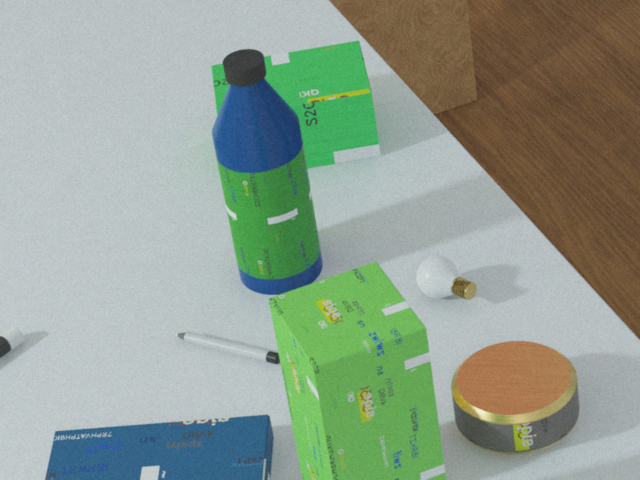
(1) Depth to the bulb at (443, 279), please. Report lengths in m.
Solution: Approximately 1.462 m
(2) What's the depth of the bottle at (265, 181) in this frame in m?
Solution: Approximately 1.452 m
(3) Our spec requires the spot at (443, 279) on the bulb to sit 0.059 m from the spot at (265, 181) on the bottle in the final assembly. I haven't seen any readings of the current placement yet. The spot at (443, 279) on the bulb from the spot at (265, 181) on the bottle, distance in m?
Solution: Approximately 0.149 m
